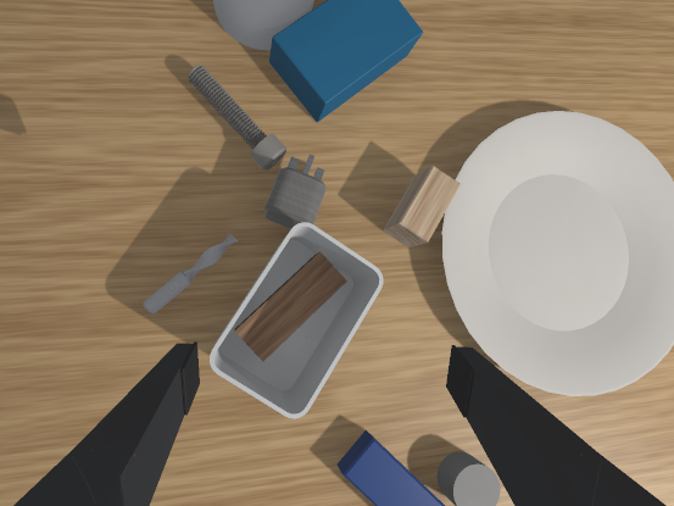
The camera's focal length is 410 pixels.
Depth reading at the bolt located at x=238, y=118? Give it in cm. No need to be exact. 31
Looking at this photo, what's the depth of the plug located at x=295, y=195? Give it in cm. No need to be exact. 29
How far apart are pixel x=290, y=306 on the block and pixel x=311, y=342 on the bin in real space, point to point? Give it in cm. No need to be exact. 4
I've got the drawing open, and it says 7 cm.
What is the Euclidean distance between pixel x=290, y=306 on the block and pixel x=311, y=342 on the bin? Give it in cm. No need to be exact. 7
